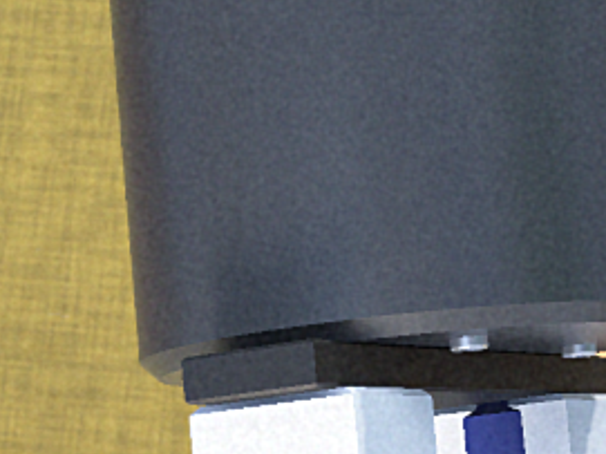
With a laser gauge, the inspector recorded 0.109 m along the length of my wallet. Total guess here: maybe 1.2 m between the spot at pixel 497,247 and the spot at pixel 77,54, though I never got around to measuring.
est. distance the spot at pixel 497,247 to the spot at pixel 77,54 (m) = 1.172
